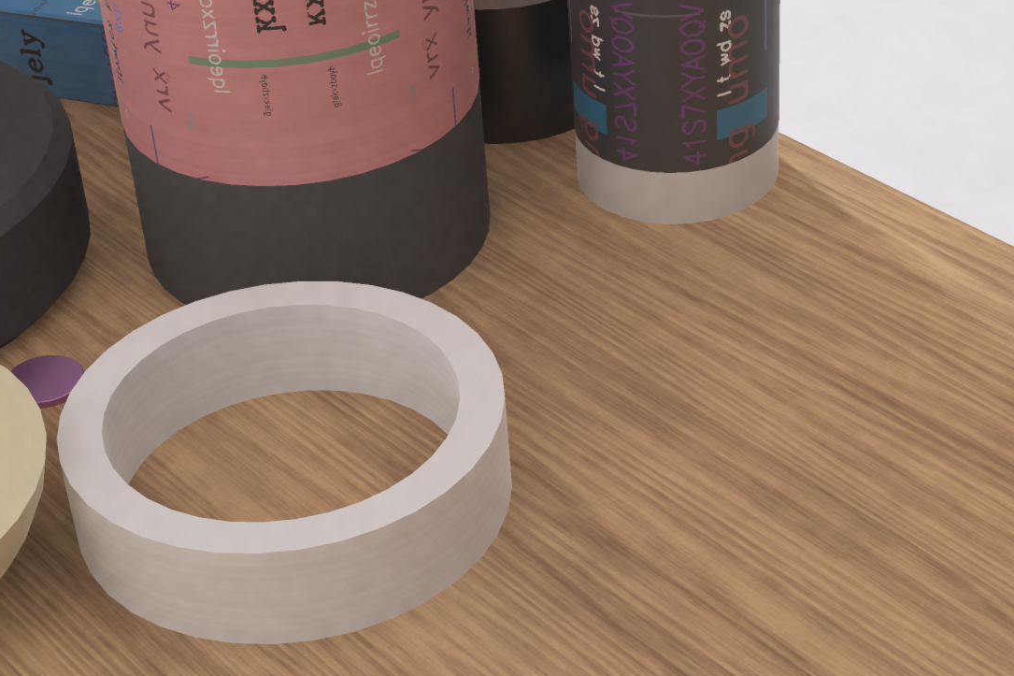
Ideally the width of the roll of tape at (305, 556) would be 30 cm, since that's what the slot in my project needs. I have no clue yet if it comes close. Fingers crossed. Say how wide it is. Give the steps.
Depth ≈ 46.8 cm
Opposite edges: (65, 483), (507, 442)
Size in pixels = √((507 - 65)² + (483 - 442)²) = 444 px
Focal length ≈ 2270 px
Actual size = depth · size in pixels / focal length = 46.8 · 444 / 2270 = 9.2 cm
